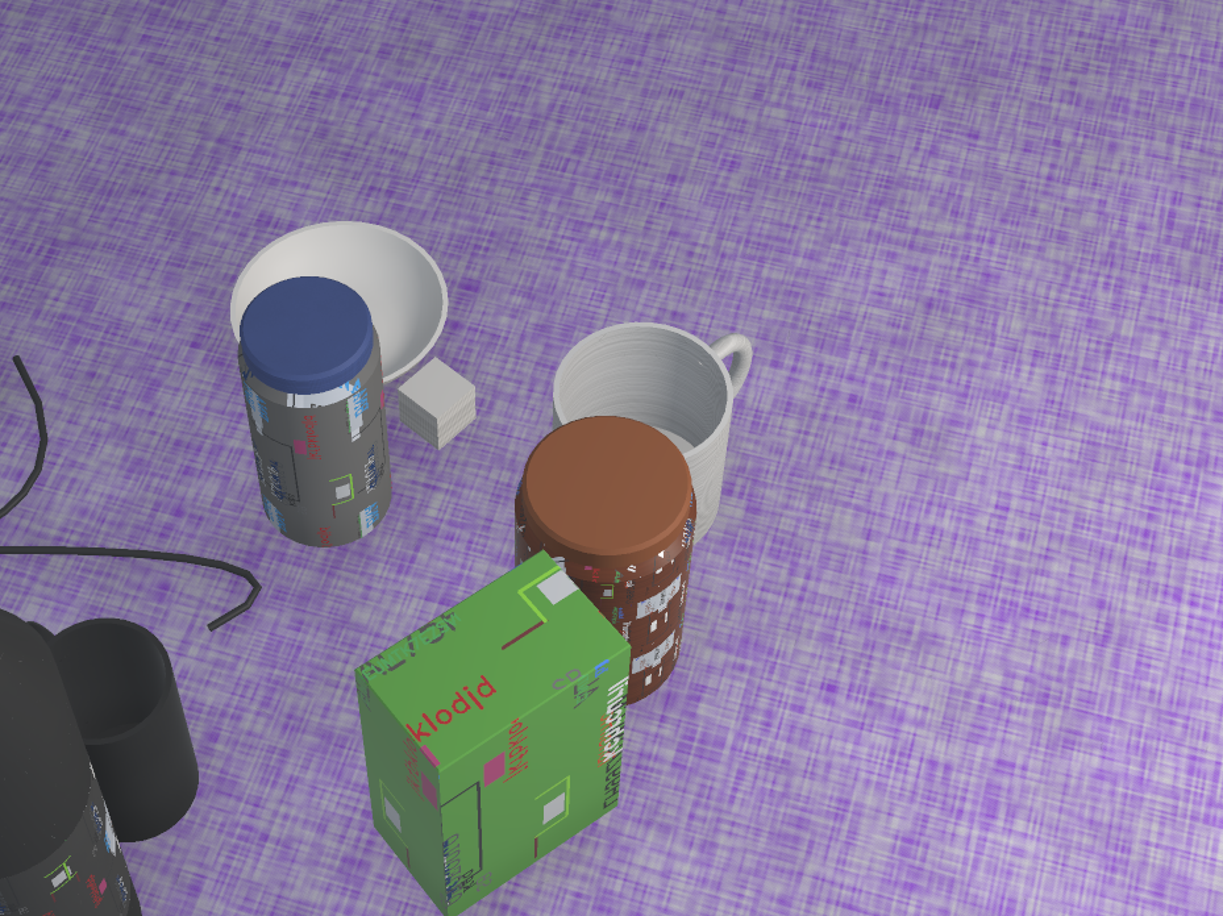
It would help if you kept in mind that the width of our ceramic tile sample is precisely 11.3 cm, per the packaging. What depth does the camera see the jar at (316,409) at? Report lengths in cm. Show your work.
Physical span ≈ 6.7 cm
Edge pixels: (249, 422), (383, 400)
Apparent span = √((383 - 249)² + (422 - 400)²) = 136 px
Focal length ≈ 2220 px
Distance from the camera = focal length · physical span / apparent span = 2220 · 6.7 / 136 = 109.4 cm
